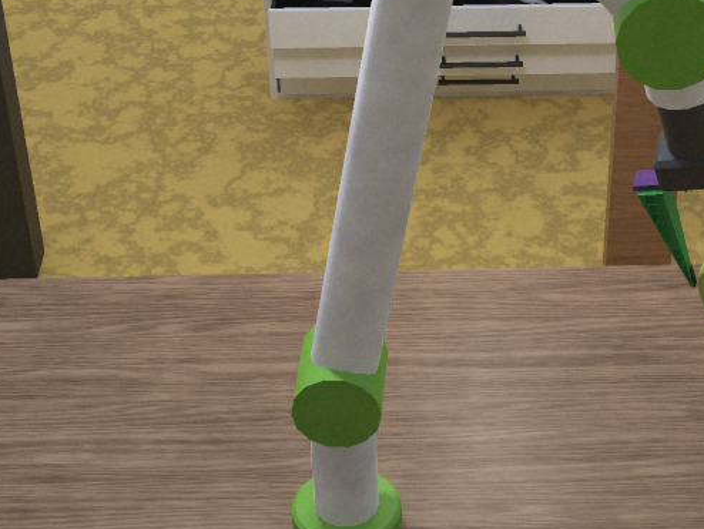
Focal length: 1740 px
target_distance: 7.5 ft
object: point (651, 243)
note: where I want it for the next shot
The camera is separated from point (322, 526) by 5.6 ft.
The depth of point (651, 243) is 10.1 ft.
